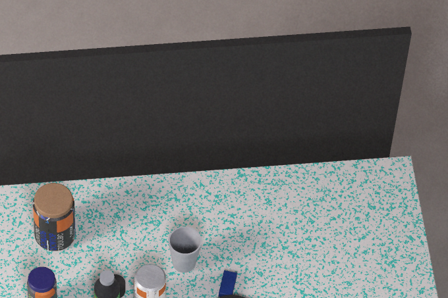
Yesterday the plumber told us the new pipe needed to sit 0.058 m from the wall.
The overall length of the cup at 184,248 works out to 0.1 m.
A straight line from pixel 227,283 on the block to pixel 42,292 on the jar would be 0.41 m long.
